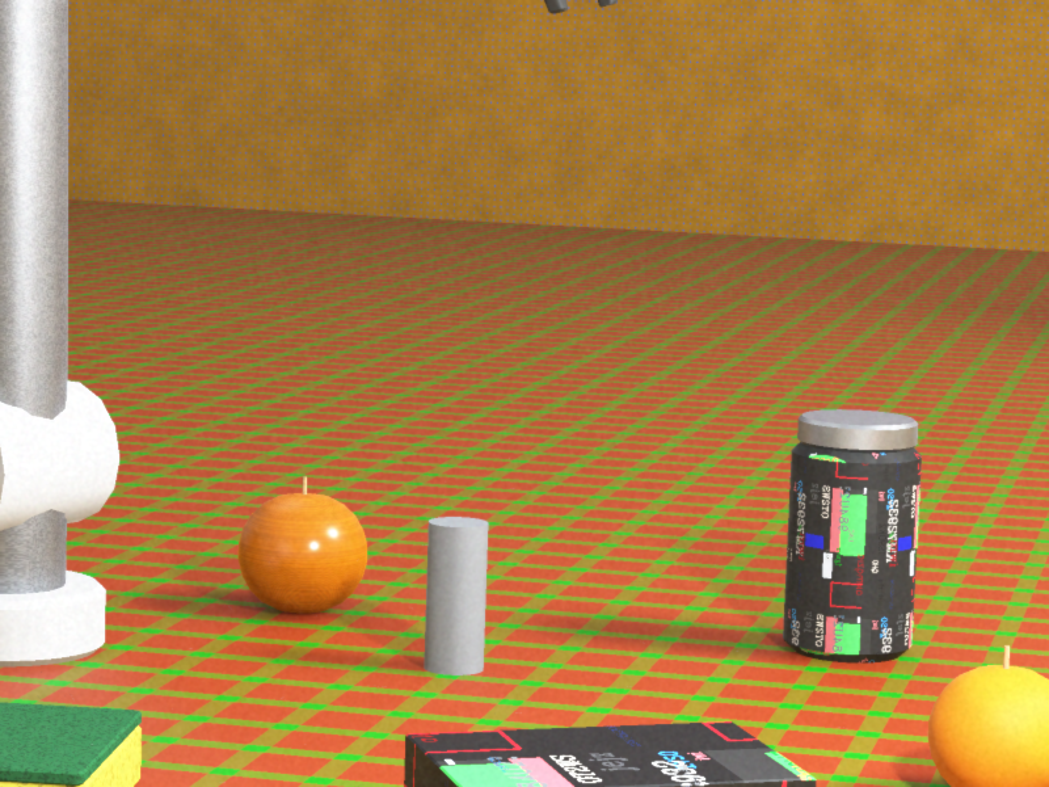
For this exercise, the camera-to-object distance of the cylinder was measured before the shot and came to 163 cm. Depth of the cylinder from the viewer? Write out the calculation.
Distance ≈ 163.0 cm (from the question)
There's nothing to calculate: the depth is 163.0 cm.
